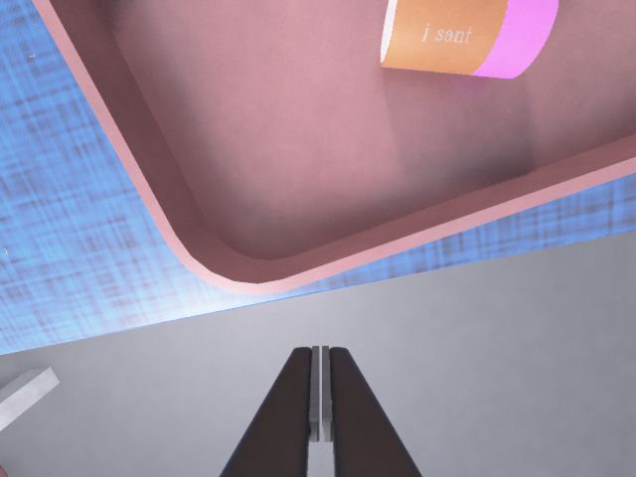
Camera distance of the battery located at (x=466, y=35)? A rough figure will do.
4 in

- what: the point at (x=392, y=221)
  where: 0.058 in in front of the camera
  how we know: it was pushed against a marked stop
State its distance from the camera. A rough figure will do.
Roughly 6 in. The 0.058 in figure must have the wrong number or unit.

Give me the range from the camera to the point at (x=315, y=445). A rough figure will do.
47 in

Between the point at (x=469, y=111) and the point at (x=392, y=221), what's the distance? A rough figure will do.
3 in

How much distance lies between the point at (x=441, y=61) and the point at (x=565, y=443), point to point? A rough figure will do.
66 in

